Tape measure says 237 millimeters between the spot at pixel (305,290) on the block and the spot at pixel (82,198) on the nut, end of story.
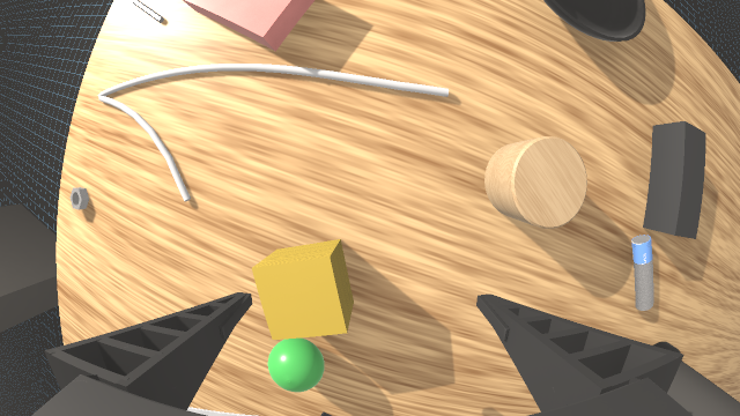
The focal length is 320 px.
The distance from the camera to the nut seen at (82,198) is 203 millimeters.
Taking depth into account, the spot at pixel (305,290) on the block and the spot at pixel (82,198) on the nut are 237 millimeters apart.
